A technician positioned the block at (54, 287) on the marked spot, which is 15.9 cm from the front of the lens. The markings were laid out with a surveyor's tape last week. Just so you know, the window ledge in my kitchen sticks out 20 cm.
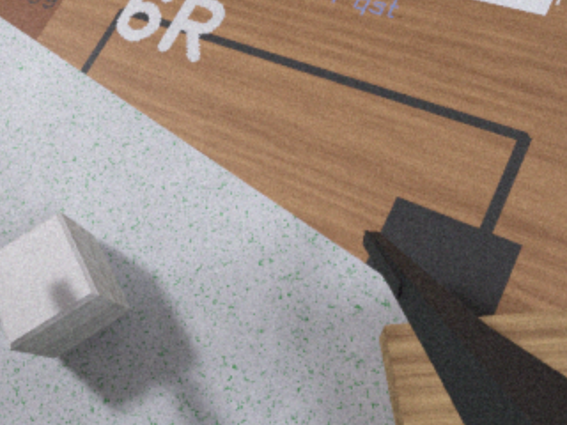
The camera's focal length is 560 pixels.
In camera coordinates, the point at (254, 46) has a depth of 21.9 cm.
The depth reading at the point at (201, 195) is 19.8 cm.
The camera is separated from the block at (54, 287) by 15.9 cm.
